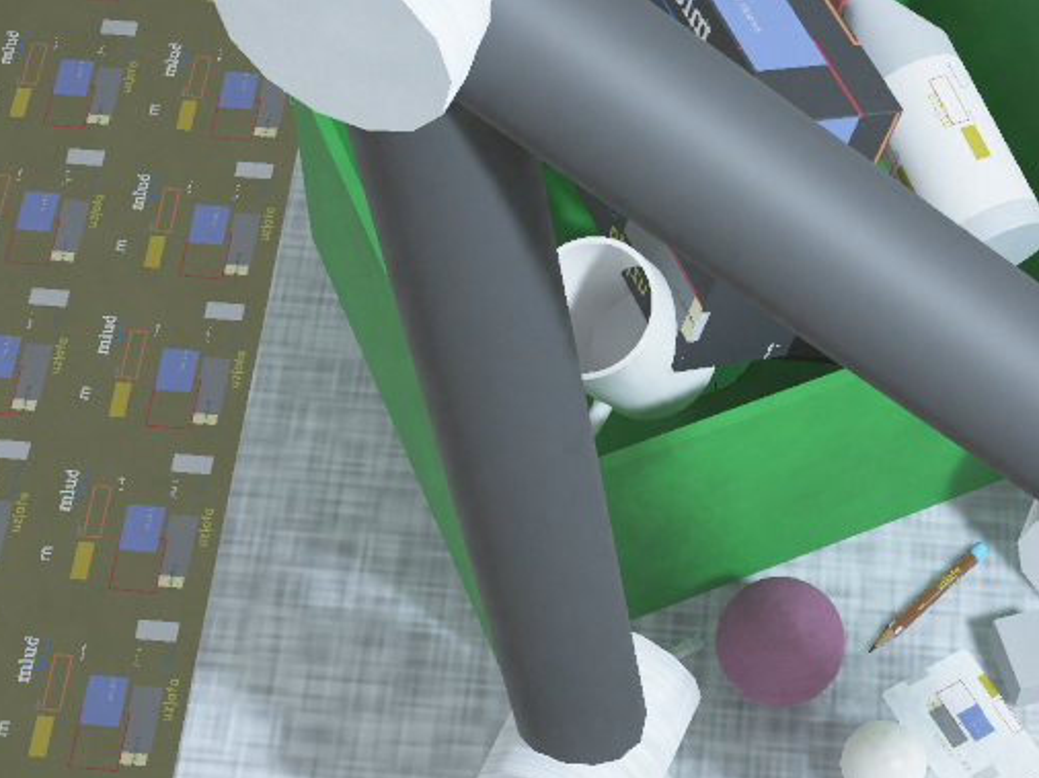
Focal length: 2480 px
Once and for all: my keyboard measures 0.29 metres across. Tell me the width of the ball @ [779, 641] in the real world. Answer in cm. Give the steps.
Depth ≈ 124.8 cm
Opposite edges: (715, 642), (844, 642)
Size in the image = 844 − 715 = 129 px
Physical size = depth × size in the image / focal length = 124.8 × 129 / 2480 = 6.5 cm
